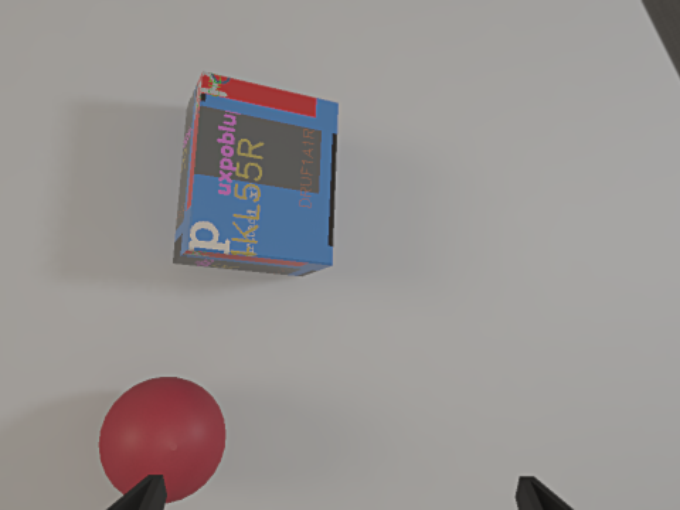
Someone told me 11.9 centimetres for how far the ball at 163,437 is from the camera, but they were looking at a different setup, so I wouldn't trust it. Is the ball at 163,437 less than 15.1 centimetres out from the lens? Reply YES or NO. NO
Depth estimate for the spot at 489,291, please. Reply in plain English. Somewhere near 30.1 centimetres.
